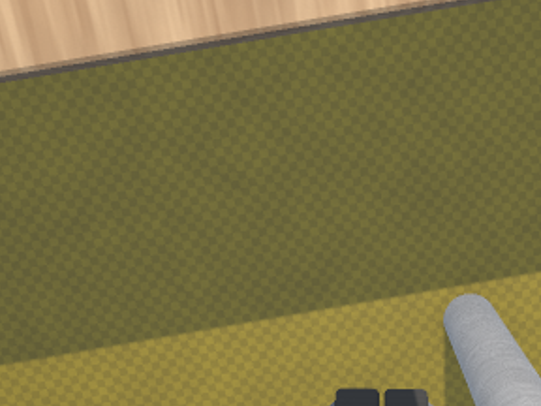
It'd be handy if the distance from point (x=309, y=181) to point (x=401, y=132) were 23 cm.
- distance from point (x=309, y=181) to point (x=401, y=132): 17 cm.
